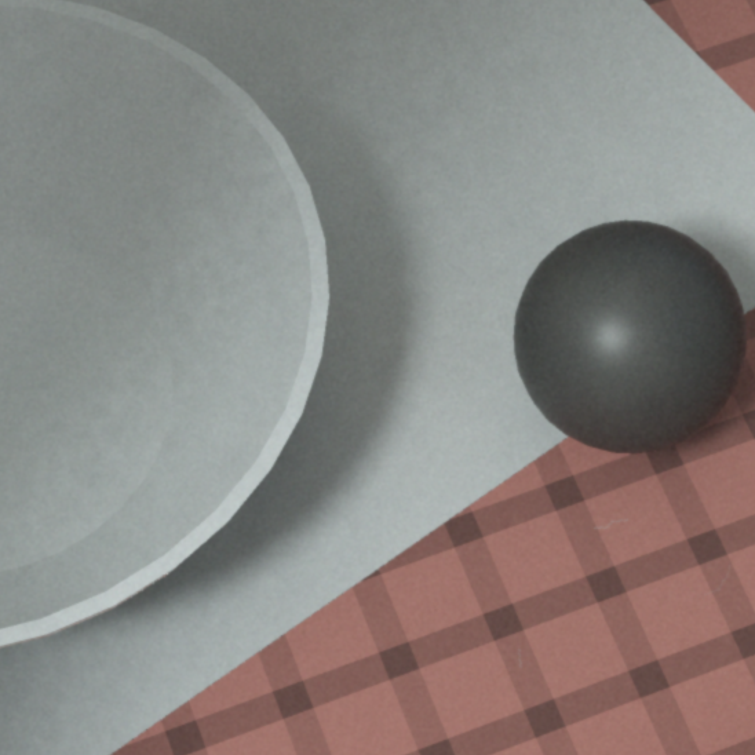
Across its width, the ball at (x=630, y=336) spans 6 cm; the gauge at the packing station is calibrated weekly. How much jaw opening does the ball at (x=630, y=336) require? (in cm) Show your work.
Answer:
Actual size = 6.0 cm (your figure)
There's nothing to calculate: the width is 6.0 cm.
